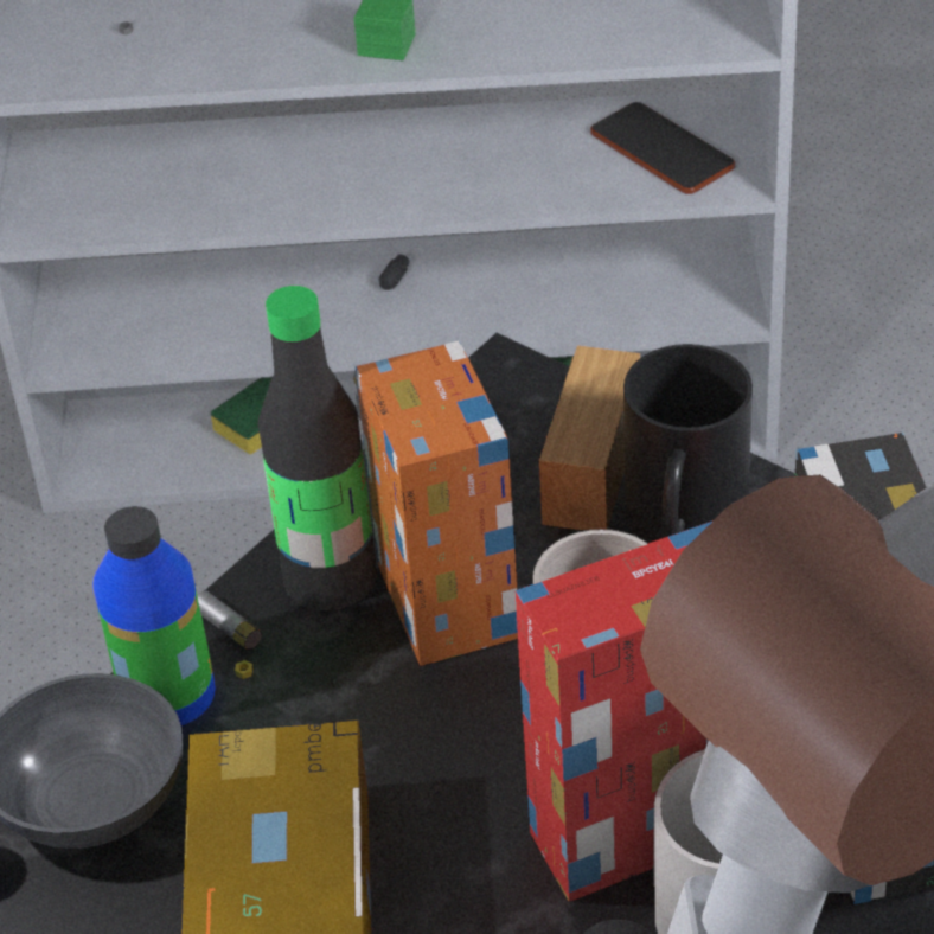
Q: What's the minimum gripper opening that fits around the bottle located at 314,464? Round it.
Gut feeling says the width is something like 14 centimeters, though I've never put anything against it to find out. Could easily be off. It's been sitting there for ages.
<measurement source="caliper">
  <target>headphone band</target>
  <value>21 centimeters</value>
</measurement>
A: 6 centimeters.
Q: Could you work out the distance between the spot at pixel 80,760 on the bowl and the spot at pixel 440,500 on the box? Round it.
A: 27 centimeters.
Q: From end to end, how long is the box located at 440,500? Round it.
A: 20 centimeters.
